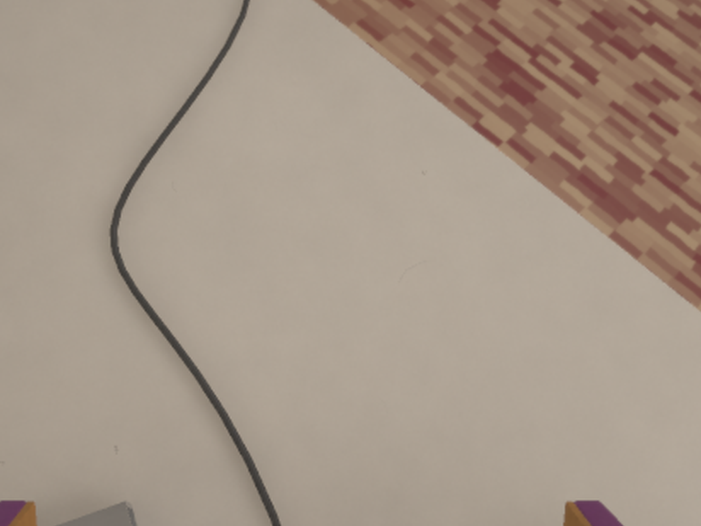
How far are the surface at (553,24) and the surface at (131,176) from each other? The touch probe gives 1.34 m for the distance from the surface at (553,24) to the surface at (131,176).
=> You said it's 1.34 m.
